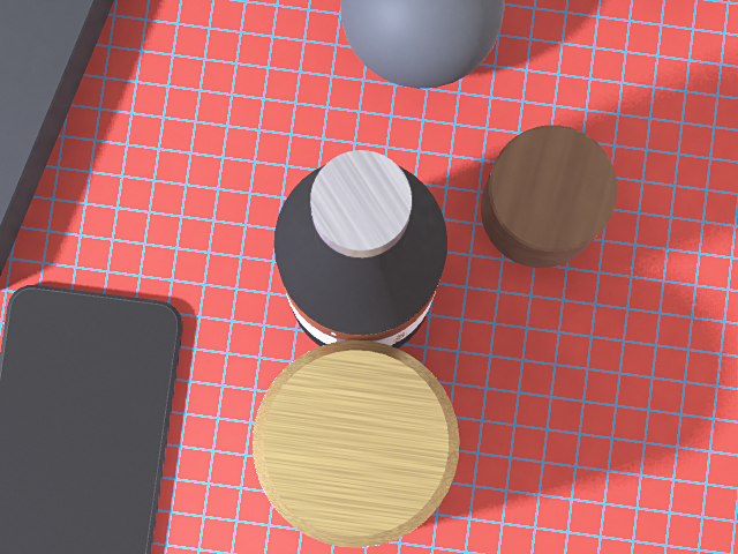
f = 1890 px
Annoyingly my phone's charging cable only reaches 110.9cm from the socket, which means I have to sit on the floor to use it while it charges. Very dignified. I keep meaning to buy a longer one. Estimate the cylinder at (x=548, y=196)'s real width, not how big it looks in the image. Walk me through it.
Depth ≈ 73.8 cm
Opposite edges: (491, 173), (607, 220)
Size in the image = √((607 − 491)² + (220 − 173)²) = 125 px
Physical size = depth × size in the image ÷ focal length = 73.8 × 125 ÷ 1890 = 4.9 cm
